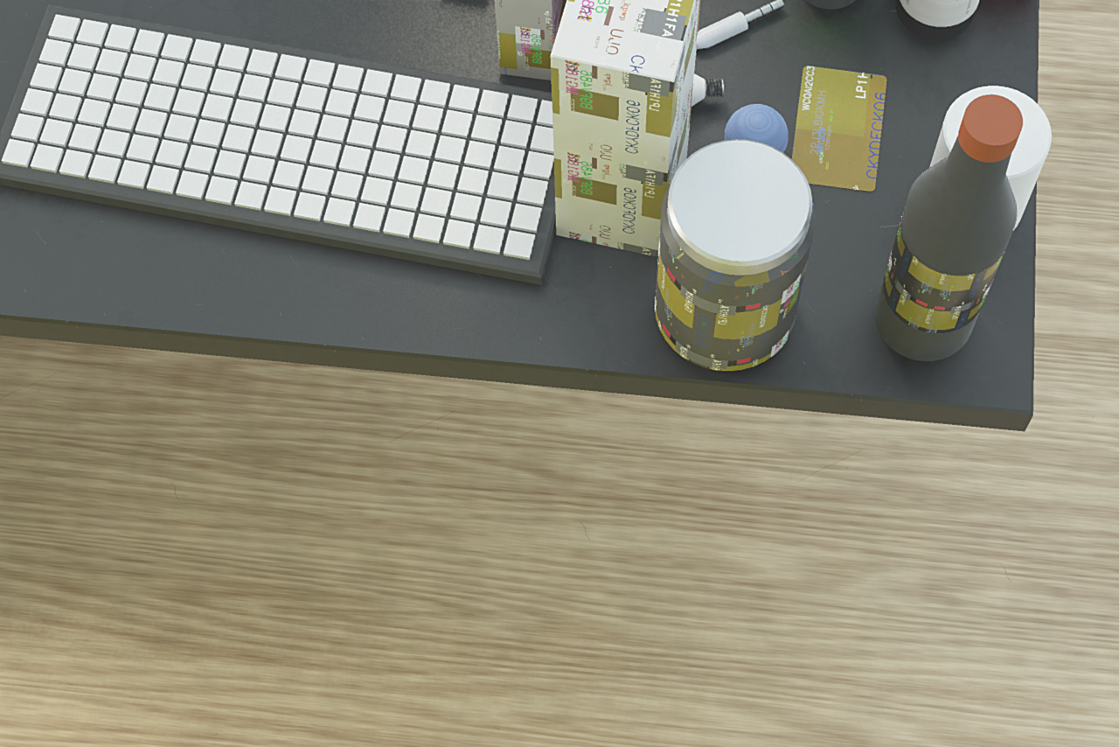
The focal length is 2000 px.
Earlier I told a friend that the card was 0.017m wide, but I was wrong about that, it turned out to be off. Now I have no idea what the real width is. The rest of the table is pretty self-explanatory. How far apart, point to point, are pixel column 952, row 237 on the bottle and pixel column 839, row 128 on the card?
Between pixel column 952, row 237 on the bottle and pixel column 839, row 128 on the card, the distance is 0.219m.
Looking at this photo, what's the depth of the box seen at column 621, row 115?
The camera is separated from the box seen at column 621, row 115 by 1.098m.
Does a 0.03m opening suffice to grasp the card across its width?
No
